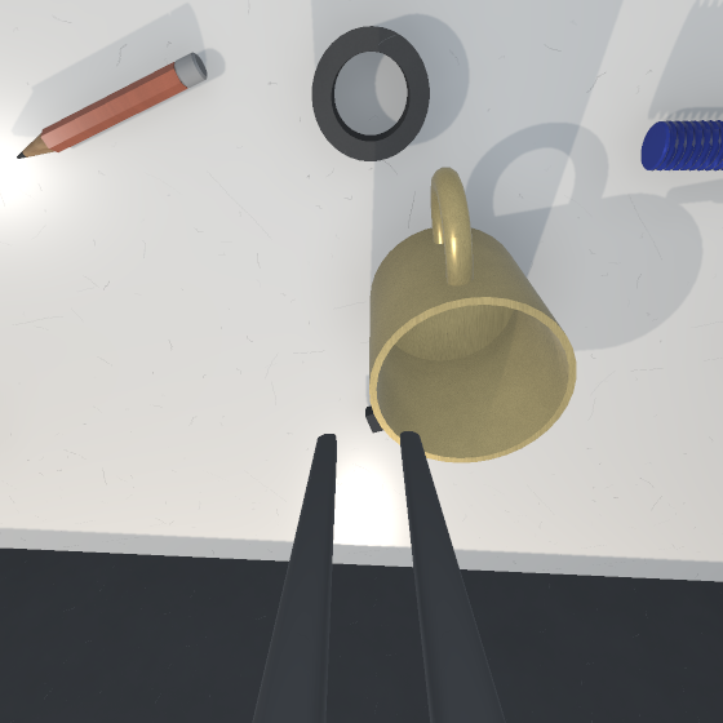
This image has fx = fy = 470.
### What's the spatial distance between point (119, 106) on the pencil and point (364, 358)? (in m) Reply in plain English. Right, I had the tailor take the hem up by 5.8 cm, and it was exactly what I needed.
Straight line: 0.171m.

